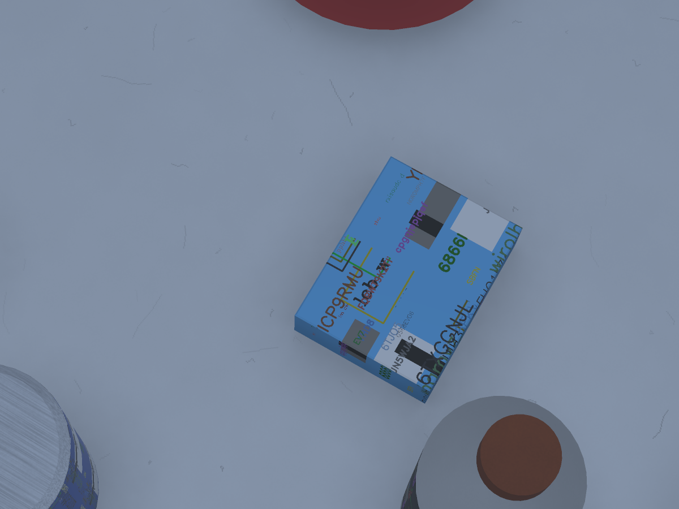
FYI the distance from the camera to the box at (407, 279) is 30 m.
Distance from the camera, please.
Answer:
About 30 inches, going by the photo. Is 30 m a typo?
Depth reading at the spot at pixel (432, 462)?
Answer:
25 inches.
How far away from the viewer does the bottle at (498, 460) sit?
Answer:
23.2 inches.
